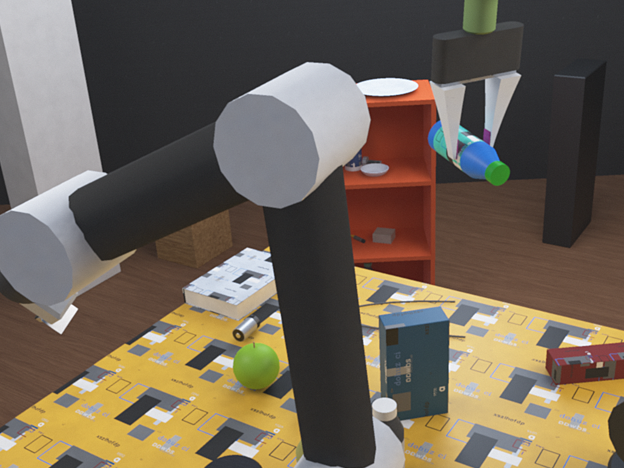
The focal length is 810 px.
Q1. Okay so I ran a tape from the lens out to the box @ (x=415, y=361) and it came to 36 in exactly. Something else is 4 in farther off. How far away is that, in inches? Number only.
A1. 40

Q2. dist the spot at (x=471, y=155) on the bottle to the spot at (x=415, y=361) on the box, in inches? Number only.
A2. 9.4

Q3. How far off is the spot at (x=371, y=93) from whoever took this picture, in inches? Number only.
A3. 89.1

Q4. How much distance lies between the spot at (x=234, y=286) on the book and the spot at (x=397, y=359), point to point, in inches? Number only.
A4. 15

